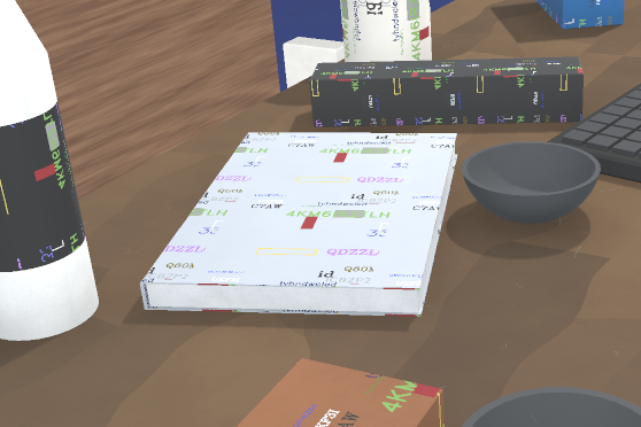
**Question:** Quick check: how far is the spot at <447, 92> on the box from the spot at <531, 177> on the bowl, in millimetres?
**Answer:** I'd say 137 mm.

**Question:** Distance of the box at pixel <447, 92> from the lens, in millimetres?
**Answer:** Its depth is about 783 mm.

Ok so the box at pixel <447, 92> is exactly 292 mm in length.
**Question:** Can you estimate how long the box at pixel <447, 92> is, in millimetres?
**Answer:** It's 292 mm long.

